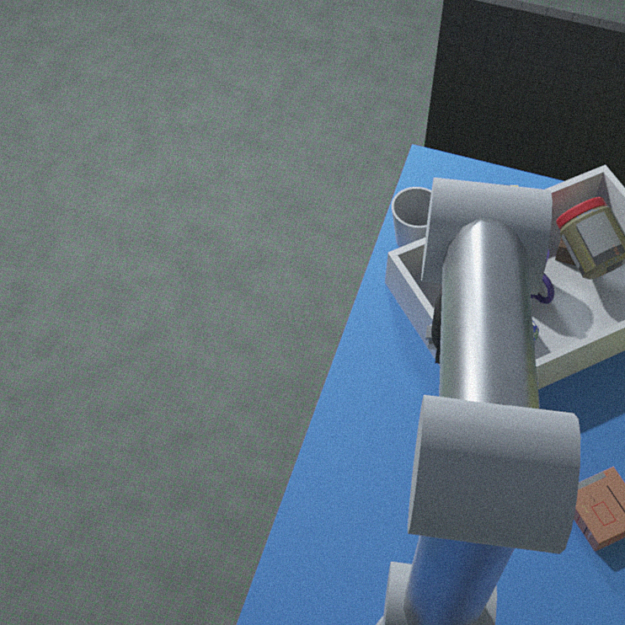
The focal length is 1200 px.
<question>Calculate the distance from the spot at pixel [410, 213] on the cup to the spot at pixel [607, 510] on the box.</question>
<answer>That's roughly 1.8 ft.</answer>
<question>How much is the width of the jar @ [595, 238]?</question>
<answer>Around 0.3 ft across.</answer>
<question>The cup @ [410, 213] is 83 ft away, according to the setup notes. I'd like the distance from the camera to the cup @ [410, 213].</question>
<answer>Roughly 6 ft. The 83 ft figure must have the wrong number or unit.</answer>
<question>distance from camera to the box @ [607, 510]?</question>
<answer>About 5.1 ft from the camera.</answer>
